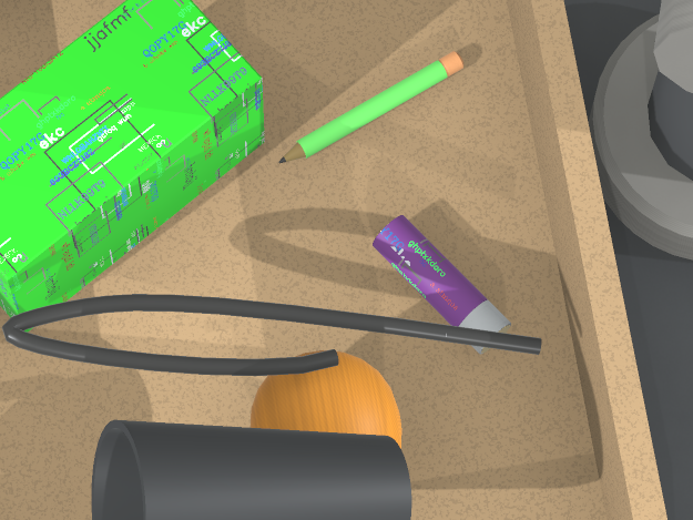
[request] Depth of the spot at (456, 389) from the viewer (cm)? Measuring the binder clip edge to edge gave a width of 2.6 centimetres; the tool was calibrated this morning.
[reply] 123.2 centimetres
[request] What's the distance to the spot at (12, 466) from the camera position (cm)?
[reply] 121.9 centimetres
